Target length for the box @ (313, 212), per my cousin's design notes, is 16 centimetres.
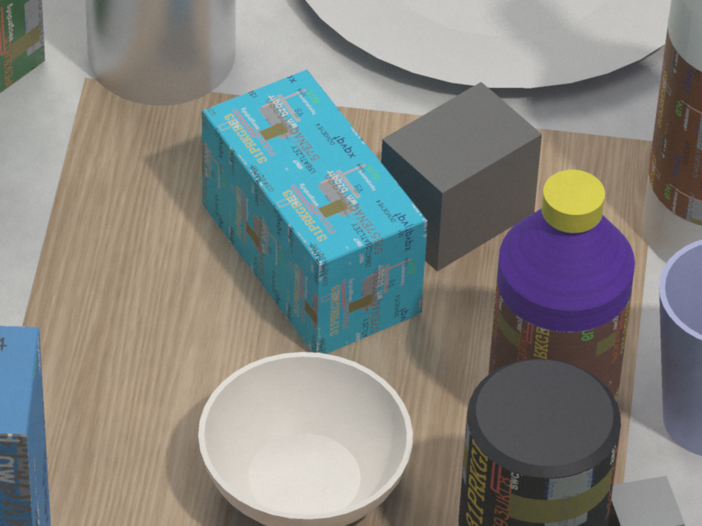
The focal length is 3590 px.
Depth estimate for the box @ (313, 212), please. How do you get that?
True size: about 14.8 cm
Opposite edges: (230, 99), (396, 323)
Size in the image = sqrt((396 - 230)^2 + (323 - 99)^2) = 279 px
Depth = focal length * true size / size in the image = 3590 * 14.8 / 279 = 190.4 cm
